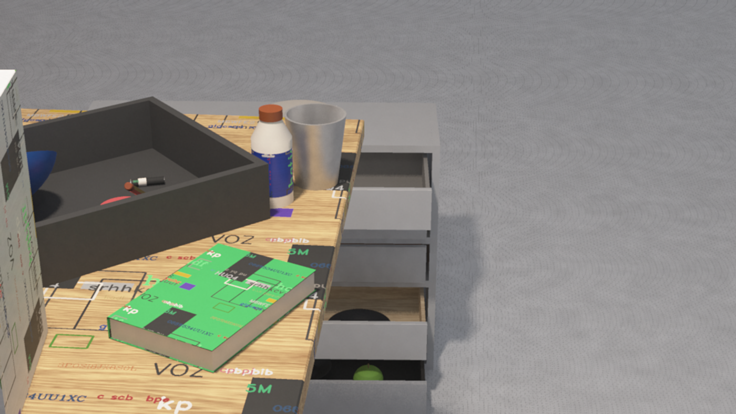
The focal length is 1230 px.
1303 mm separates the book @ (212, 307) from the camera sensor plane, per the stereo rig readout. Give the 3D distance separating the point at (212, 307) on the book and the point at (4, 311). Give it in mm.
250mm
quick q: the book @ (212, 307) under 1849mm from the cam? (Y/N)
Y
